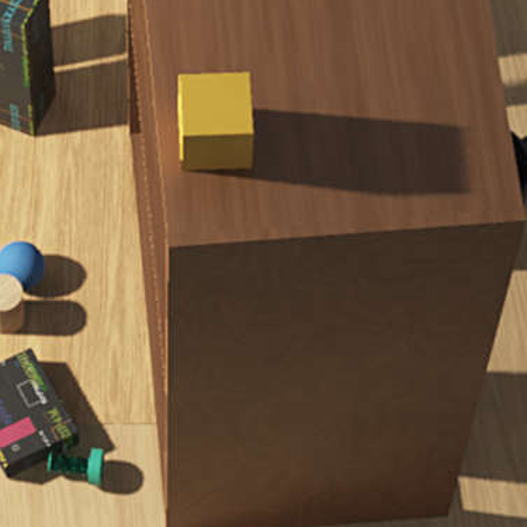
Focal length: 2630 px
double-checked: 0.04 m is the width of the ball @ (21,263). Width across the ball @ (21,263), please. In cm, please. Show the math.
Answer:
Real span ≈ 4.0 cm (from the question)
Answer: 4.0 cm
